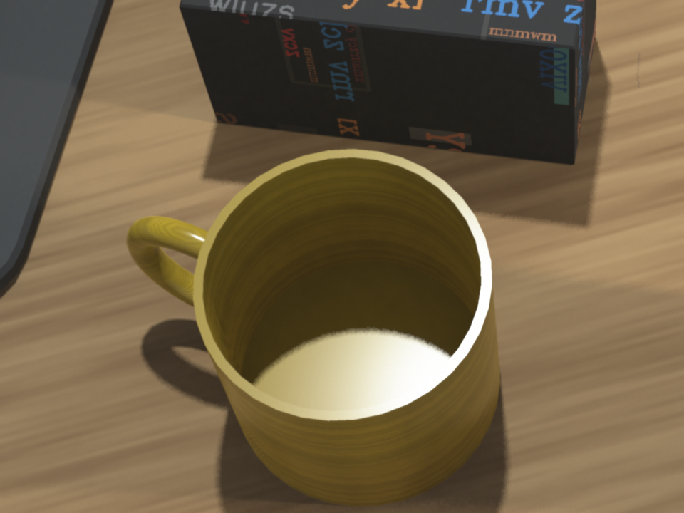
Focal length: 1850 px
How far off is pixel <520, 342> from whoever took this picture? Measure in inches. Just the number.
25.1
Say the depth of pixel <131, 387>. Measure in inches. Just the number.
25.4
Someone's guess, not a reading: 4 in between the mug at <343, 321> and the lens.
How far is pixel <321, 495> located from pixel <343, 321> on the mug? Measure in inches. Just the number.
2.5
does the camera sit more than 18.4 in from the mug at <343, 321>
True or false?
true
